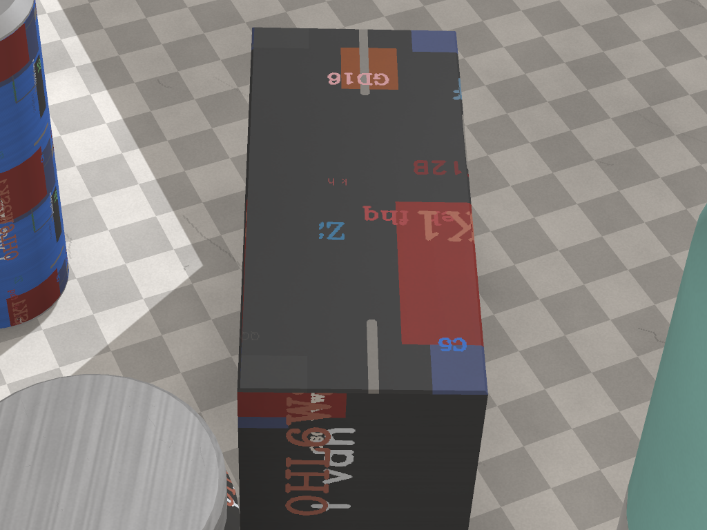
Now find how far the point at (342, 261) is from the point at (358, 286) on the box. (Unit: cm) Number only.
1.1
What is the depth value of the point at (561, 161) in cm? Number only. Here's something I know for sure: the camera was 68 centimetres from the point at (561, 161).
68
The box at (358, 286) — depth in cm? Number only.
50
